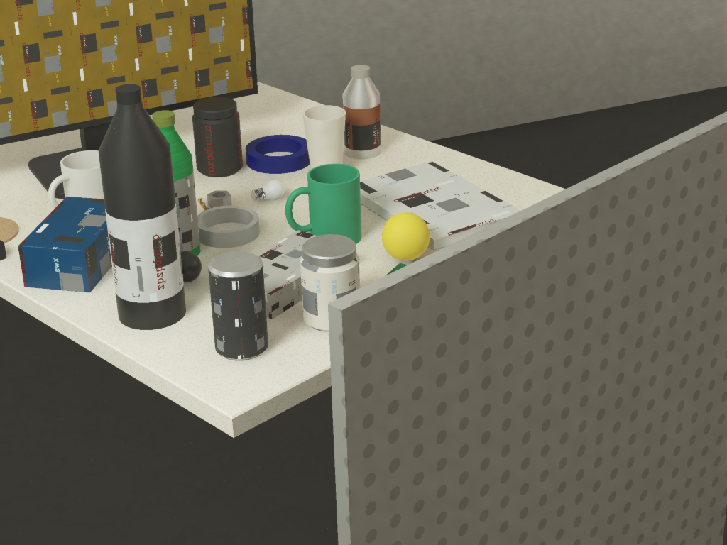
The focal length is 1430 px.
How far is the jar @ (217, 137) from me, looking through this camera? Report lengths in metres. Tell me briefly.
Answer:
I'd estimate 2.22 metres.
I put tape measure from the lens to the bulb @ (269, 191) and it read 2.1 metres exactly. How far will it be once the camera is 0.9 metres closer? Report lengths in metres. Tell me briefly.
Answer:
That comes to 1.2 metres.
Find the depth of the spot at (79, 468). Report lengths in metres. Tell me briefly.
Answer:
Depth: 3.1 metres.
